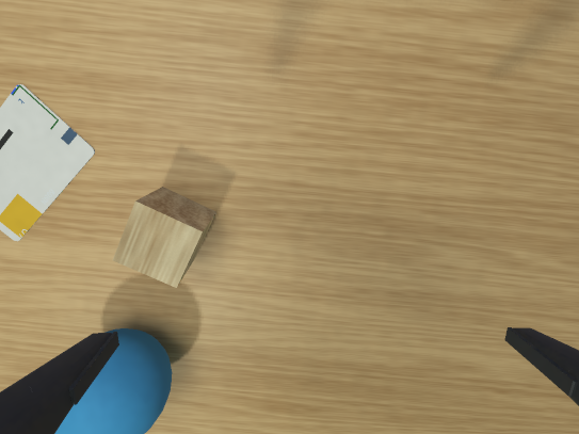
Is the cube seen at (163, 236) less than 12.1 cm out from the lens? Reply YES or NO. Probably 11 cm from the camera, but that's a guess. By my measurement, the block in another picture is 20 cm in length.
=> NO
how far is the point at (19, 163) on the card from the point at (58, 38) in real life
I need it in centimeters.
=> 7.7
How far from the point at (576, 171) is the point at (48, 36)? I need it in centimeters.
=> 31.8
